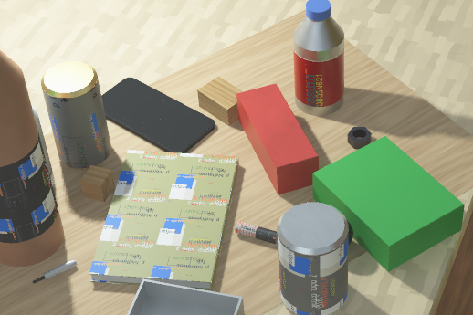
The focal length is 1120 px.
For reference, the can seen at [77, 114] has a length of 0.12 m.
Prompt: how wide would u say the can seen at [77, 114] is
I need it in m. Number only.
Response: 0.06

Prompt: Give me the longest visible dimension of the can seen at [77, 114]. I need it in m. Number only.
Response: 0.12

